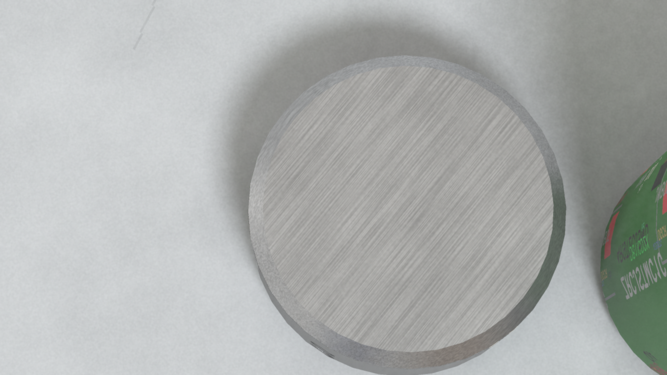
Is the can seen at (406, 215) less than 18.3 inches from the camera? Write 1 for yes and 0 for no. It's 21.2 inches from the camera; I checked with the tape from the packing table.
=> 0
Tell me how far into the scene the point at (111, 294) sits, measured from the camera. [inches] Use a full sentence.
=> The z-distance from the camera to the point at (111, 294) is 22.7 inches.
